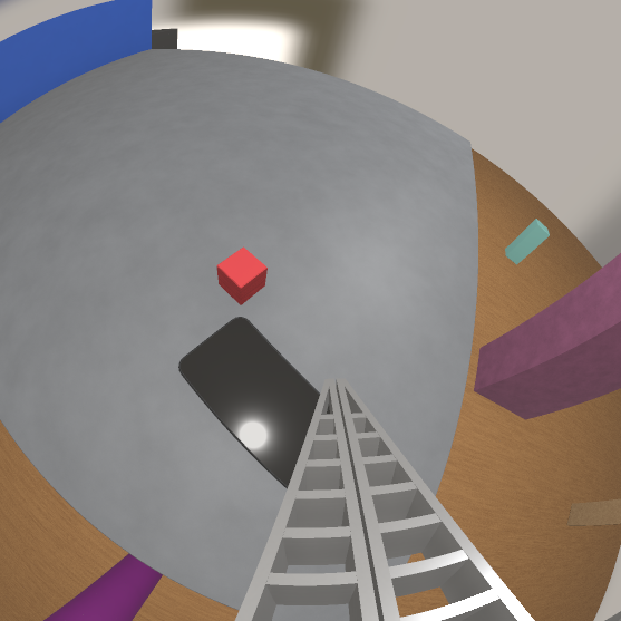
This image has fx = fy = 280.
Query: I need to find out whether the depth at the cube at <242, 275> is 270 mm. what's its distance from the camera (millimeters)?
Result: approximately 233 mm
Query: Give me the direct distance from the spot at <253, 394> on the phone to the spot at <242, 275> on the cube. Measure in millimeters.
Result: approximately 100 mm
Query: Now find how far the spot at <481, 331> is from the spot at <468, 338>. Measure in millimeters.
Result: approximately 1498 mm
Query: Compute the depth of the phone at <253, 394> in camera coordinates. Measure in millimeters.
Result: approximately 213 mm
